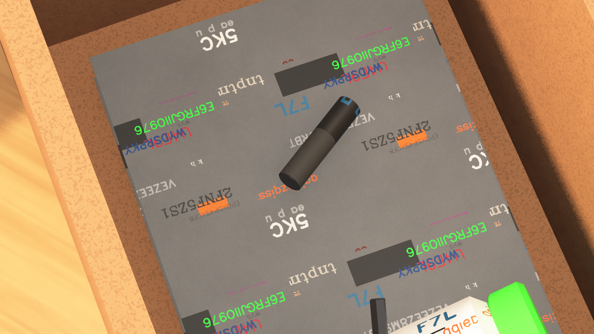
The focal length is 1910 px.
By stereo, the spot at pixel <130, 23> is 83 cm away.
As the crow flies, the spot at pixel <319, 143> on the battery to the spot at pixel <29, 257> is 13.1 cm.
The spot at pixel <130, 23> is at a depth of 83 cm.
